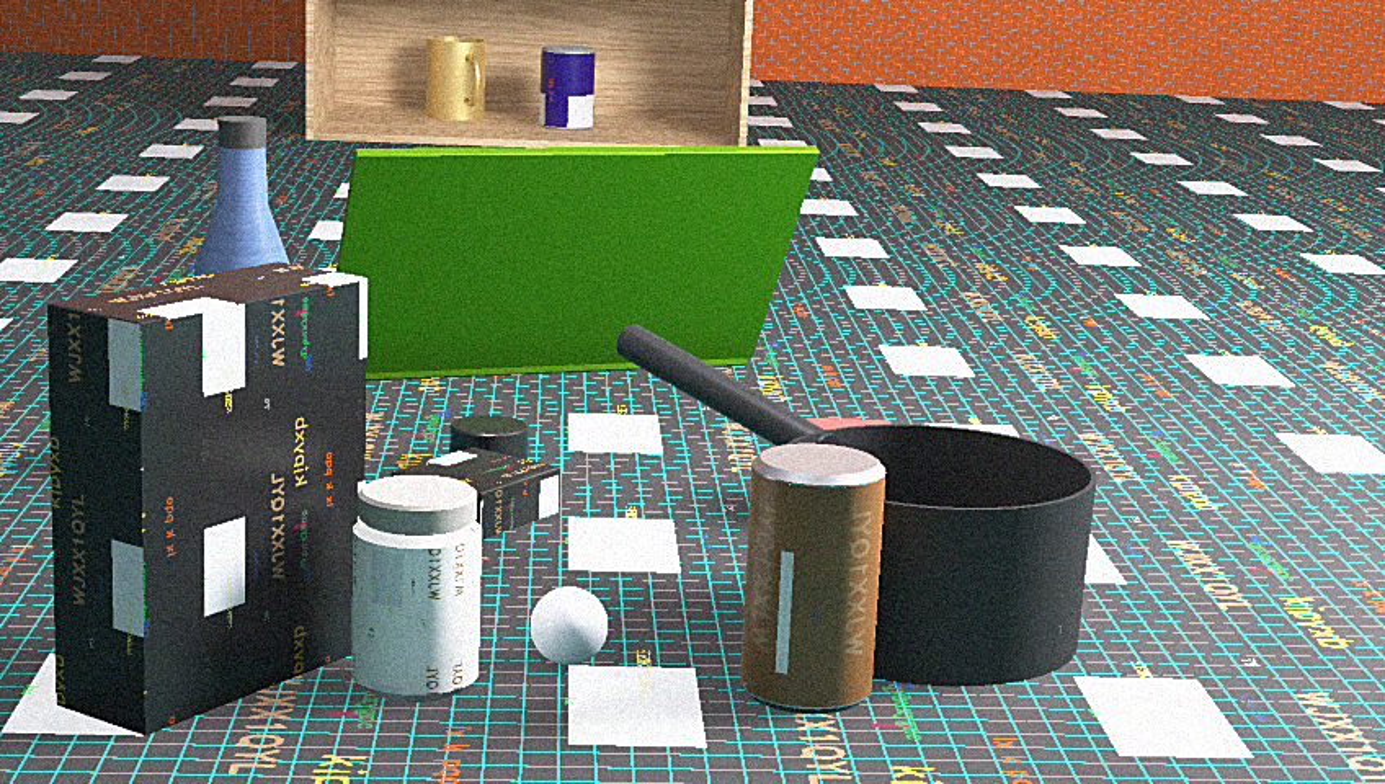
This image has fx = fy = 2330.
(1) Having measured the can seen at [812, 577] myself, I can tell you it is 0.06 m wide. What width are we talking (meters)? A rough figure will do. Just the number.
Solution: 0.06
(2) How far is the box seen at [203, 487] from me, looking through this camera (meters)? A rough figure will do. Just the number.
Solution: 1.02
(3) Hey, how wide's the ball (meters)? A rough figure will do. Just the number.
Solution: 0.04
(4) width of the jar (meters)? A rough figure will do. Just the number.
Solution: 0.06
